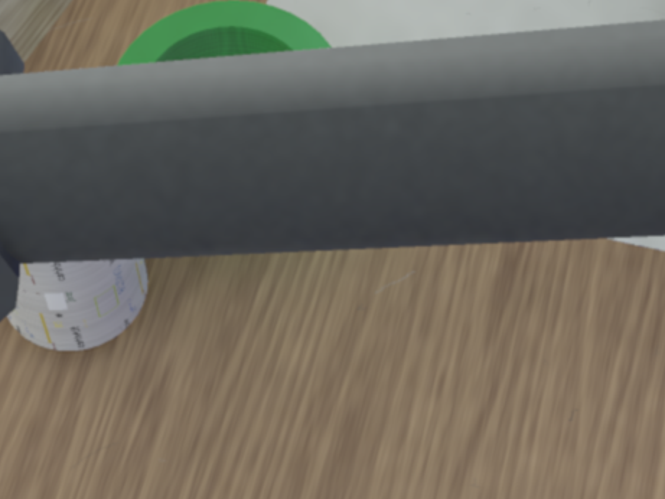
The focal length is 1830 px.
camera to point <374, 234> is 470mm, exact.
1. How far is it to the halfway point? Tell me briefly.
It works out to 235mm.
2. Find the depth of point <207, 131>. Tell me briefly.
In camera coordinates, point <207, 131> has a depth of 470mm.
